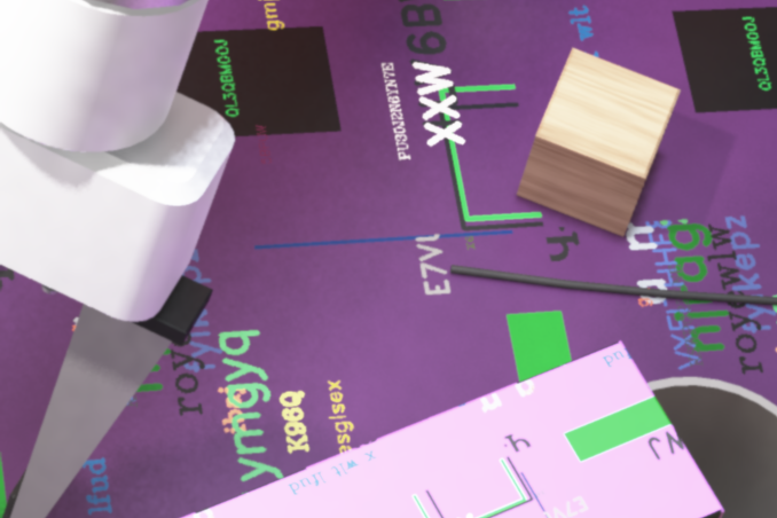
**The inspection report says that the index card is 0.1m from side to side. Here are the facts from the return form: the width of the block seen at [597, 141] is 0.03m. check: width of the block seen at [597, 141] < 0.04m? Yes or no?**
Yes

